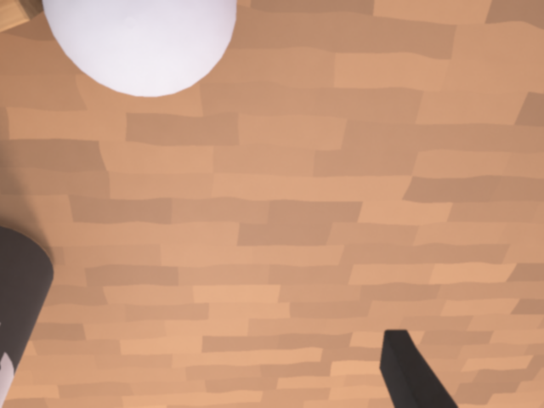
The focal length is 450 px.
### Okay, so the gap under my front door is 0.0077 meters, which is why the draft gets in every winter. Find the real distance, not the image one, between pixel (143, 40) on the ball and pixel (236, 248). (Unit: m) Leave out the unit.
0.135

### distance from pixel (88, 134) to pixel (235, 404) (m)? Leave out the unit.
0.216

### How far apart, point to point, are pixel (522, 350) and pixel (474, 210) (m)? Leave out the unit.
0.139

